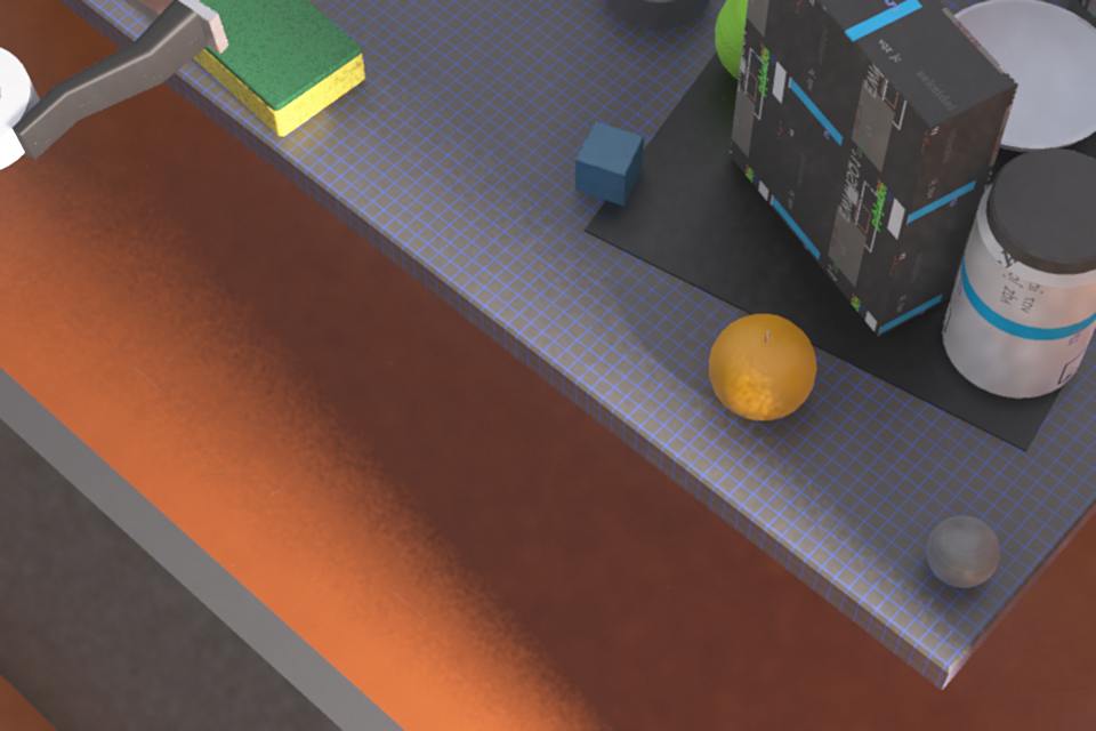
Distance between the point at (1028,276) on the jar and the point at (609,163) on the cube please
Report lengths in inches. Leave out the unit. 11.3
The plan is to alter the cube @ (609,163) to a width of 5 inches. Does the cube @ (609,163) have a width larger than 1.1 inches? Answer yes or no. Yes
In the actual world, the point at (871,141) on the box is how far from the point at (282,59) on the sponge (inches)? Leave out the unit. 16.1
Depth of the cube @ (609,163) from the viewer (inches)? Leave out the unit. 49.2
